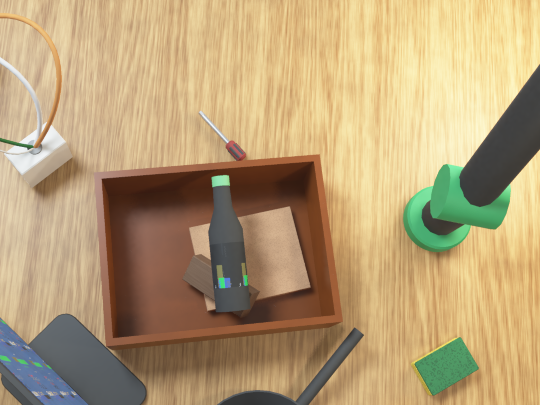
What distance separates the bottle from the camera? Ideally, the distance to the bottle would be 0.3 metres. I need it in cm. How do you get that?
Real span ~ 23.1 cm
Edges: (219, 175), (233, 311)
Span in pixels = sqrt((233 - 219)**2 + (311 - 175)**2) = 137 px
Focal length ~ 720 px
Depth = focal length * real span / span in pixels = 720 * 23.1 / 137 = 121.4 cm
